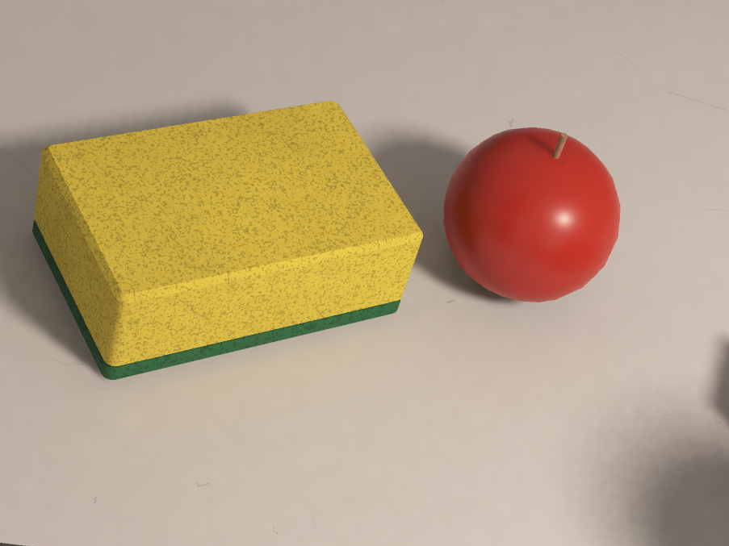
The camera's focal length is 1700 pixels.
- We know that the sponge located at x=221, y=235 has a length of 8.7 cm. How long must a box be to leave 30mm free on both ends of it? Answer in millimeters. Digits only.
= 147
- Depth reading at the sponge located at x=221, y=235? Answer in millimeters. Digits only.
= 406
